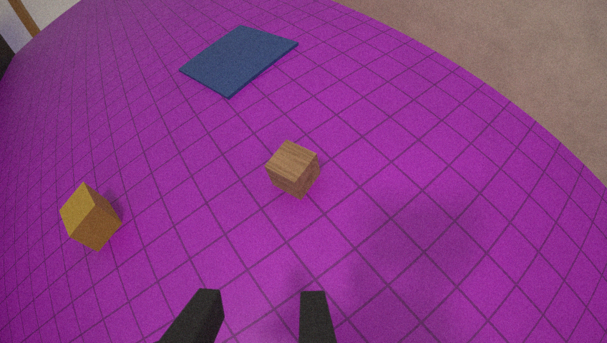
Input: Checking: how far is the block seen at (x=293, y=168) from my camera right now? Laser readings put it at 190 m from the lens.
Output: That 190 m doesn't fit this picture. I'd estimate 193mm.
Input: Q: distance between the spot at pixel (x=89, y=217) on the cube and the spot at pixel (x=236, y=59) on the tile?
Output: Roughly 226mm
